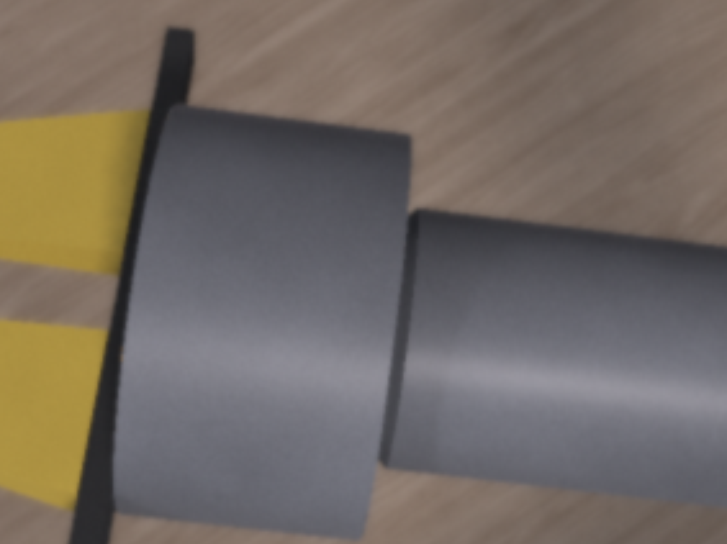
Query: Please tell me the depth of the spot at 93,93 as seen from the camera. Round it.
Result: 134 cm
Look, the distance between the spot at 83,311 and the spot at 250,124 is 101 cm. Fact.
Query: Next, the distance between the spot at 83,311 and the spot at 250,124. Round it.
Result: 101 cm
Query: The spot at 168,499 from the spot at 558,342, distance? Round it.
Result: 7 cm
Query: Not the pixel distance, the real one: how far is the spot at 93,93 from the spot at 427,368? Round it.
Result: 106 cm
